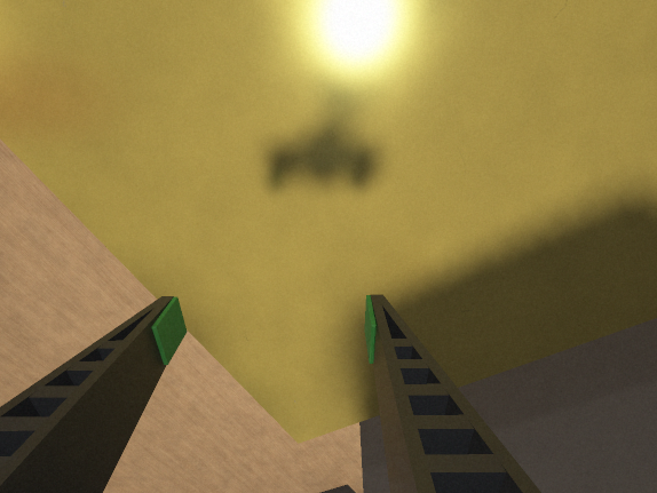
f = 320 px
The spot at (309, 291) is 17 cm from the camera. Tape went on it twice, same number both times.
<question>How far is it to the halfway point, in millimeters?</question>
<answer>85</answer>
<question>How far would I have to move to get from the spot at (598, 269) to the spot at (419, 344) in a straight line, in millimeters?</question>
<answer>145</answer>
